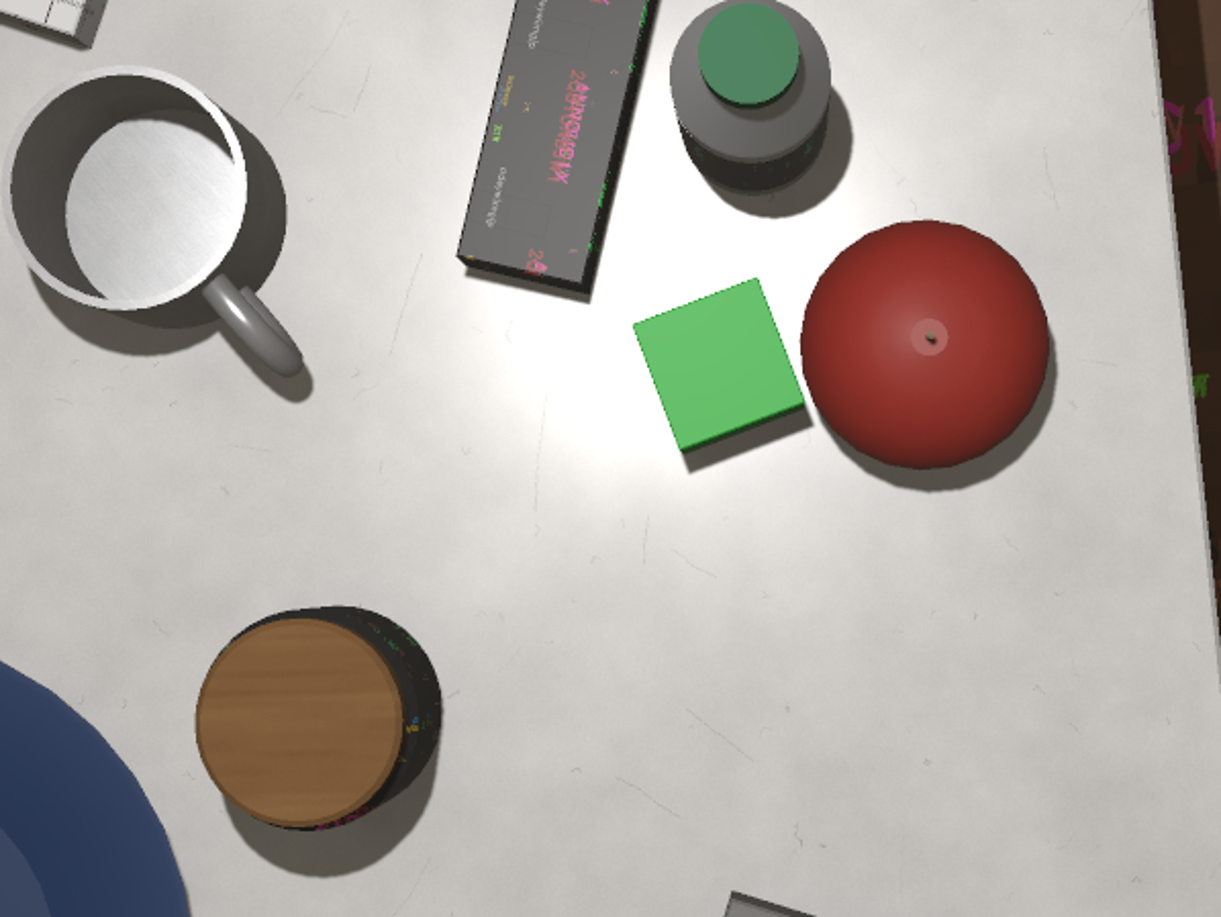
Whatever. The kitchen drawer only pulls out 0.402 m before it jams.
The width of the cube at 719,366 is 0.043 m.
